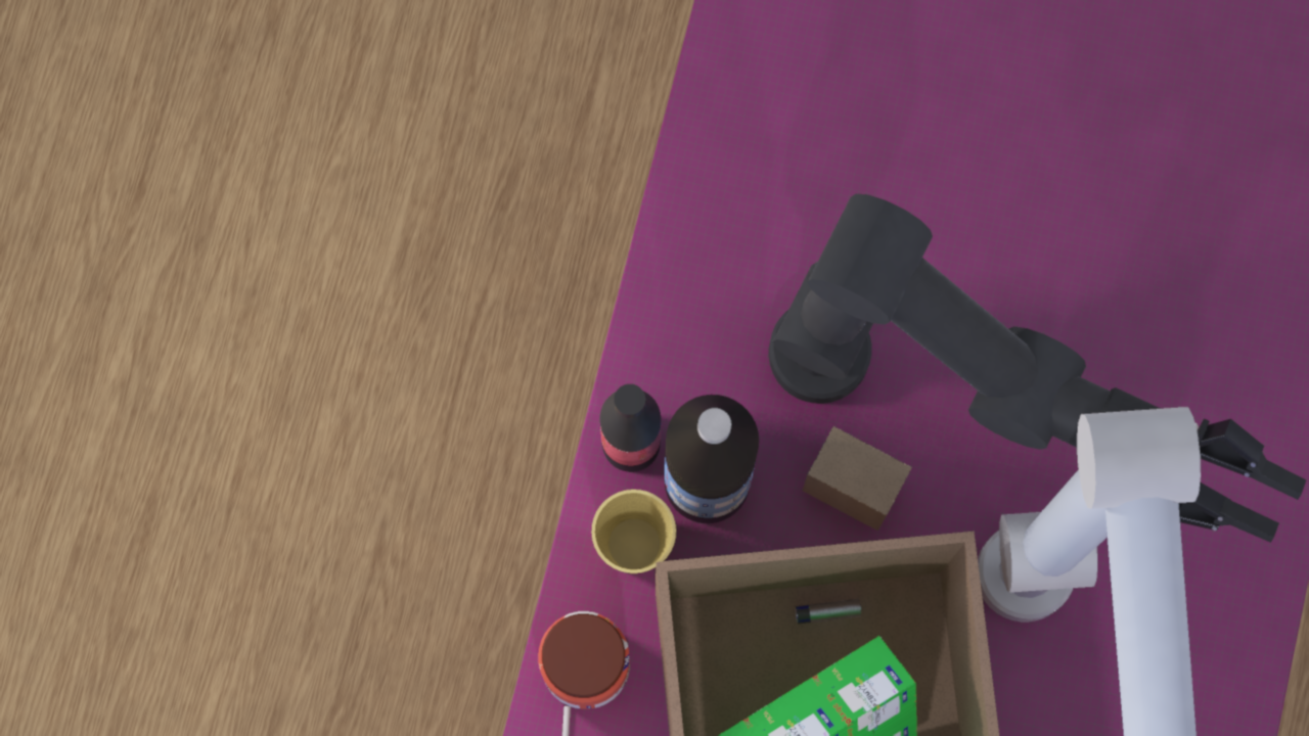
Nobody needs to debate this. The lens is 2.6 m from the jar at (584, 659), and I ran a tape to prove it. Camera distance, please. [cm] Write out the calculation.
Depth ~ 260.0 cm, as given
Answer: 260.0 cm
